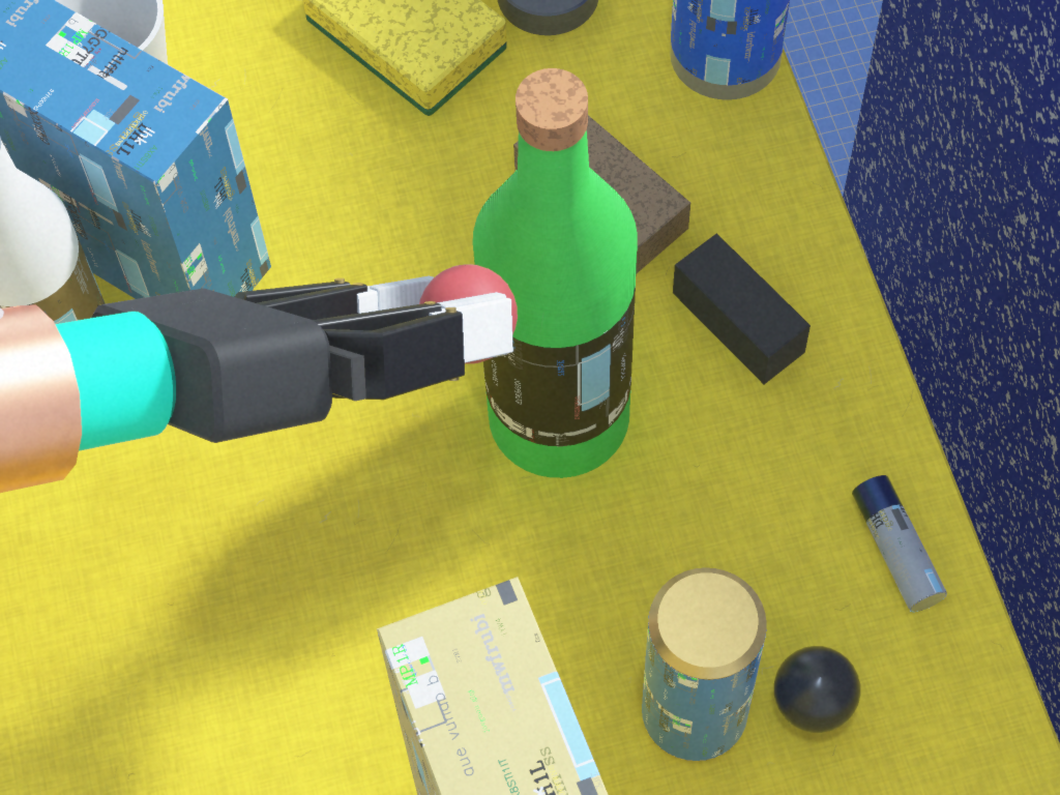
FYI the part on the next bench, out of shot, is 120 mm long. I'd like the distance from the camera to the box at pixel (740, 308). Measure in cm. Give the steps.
Real size ≈ 8.1 cm
Endpoints: (687, 255), (793, 361)
Size in pixels = √((793 - 687)² + (361 - 255)²) = 150 px
Focal length ≈ 2190 px
Depth = focal length · real size / size in pixels = 2190 · 8.1 / 150 = 118.3 cm
